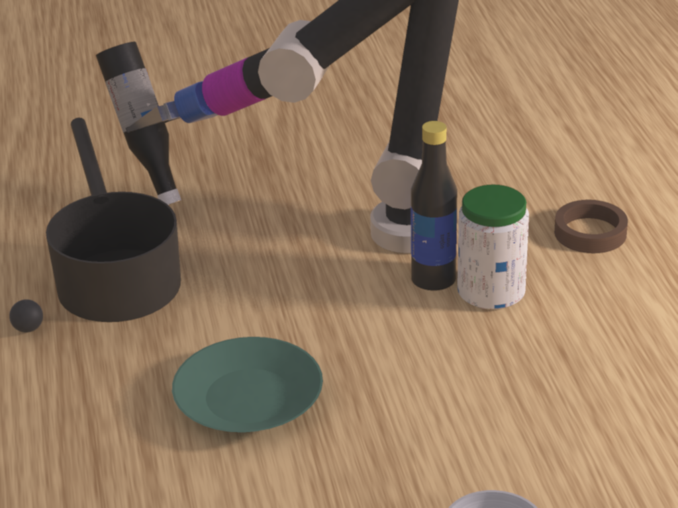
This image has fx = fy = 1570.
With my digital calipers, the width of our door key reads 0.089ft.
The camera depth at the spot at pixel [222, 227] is 7.2ft.
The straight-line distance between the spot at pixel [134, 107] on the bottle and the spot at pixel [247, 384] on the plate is 1.6ft.
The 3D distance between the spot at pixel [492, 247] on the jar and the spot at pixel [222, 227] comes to 1.4ft.
